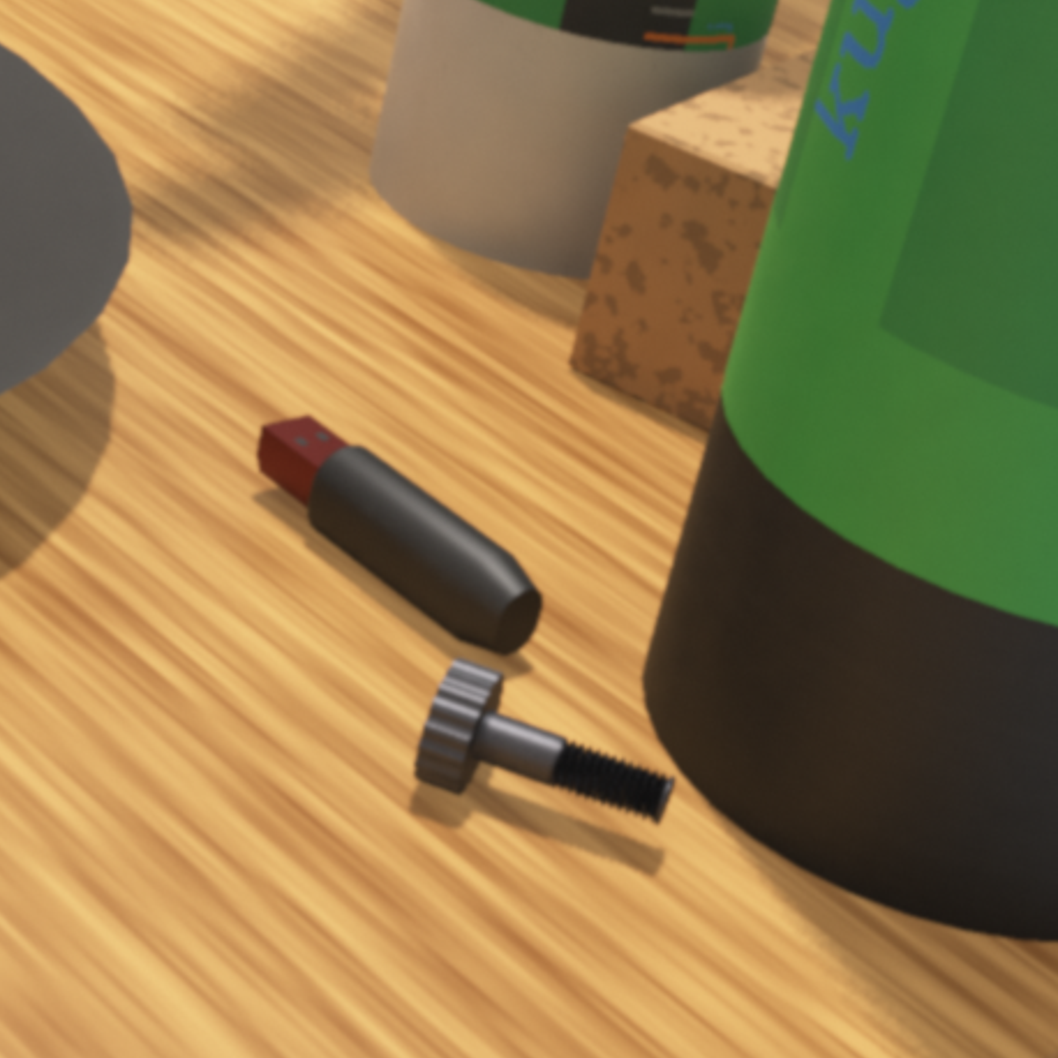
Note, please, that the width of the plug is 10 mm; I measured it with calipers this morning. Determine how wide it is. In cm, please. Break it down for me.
Actual span ≈ 1.0 cm (from the question)
No estimate is needed, so the answer is 1.0 cm.
